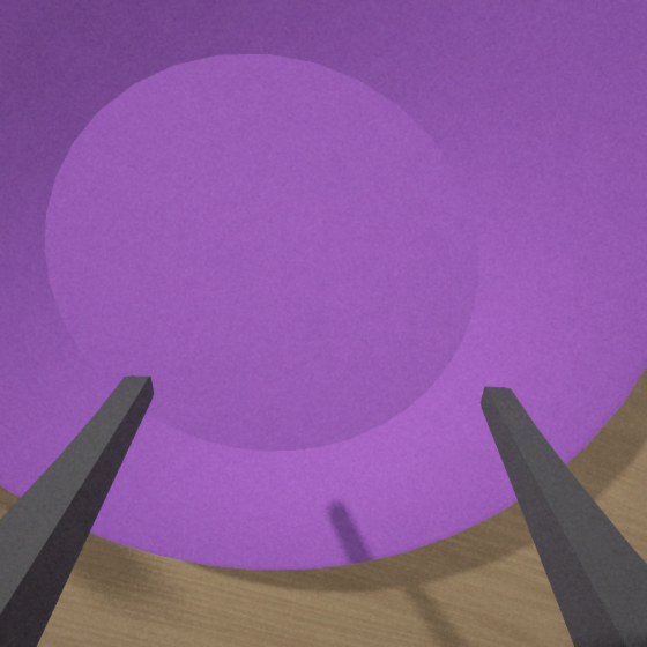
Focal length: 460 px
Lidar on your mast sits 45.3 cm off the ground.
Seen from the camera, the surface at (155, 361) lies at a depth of 15.9 cm.
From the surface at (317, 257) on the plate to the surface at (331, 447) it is 8 cm.
